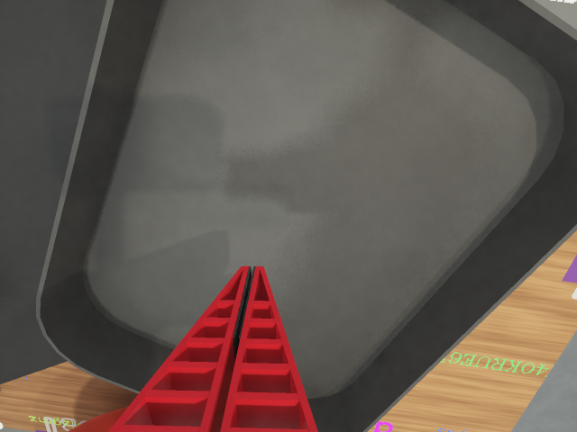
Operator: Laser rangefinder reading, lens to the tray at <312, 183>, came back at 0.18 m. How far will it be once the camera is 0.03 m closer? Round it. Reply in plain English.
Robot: Going by the figure you gave, it's 0.15 m.
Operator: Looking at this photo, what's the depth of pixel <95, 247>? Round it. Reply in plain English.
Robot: Depth: 0.21 m.
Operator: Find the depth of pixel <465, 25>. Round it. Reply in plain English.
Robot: 0.15 m from the camera.
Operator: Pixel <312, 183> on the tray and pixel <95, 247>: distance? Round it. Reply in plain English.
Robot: 0.14 m
